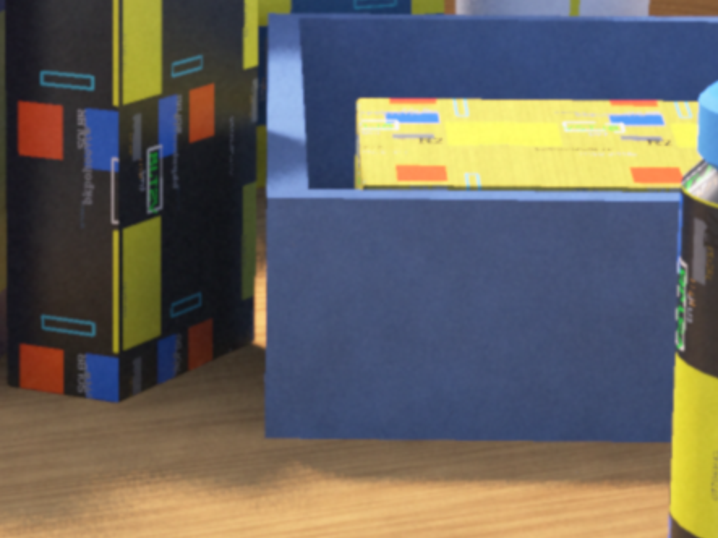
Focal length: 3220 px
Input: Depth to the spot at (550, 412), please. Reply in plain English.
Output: About 98.4cm from the camera.
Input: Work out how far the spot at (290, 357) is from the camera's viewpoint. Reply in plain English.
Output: I'd say 97.8cm.
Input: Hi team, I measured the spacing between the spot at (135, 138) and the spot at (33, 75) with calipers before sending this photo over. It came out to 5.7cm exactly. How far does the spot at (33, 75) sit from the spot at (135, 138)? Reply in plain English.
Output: The stated value is 5.7cm.
